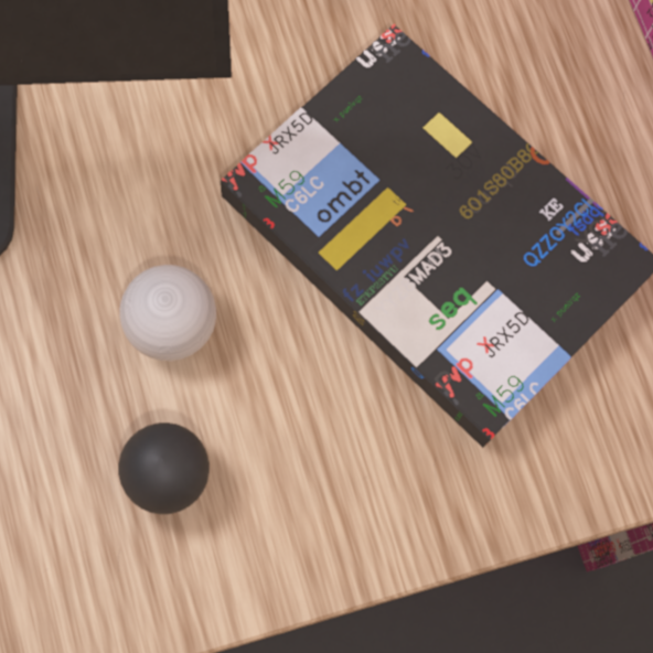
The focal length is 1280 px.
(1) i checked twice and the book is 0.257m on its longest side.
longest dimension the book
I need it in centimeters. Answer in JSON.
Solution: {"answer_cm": 25.7}
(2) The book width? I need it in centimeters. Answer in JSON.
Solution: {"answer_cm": 18.2}
